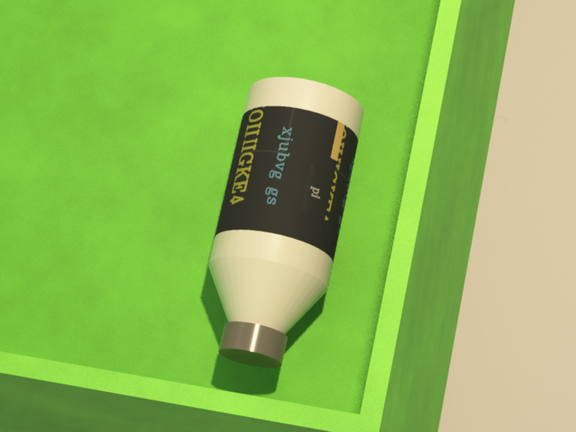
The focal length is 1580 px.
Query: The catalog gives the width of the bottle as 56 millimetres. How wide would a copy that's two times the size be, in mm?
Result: 112 millimetres
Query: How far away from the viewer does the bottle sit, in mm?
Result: 718 millimetres
